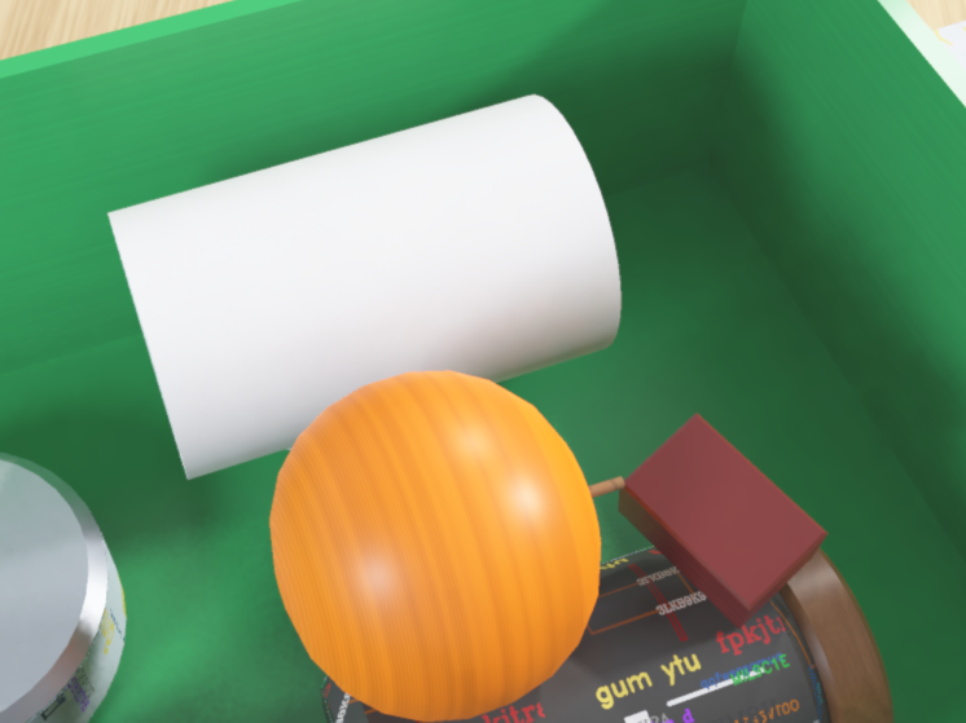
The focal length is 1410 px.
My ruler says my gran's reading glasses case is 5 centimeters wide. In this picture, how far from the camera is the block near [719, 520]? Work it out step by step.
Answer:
True span ≈ 3.7 cm
Endpoints: (653, 453), (785, 583)
Span in the image = √((785 - 653)² + (583 - 453)²) = 185 px
Depth = focal length · true span / span in the image = 1410 · 3.7 / 185 = 28.2 cm
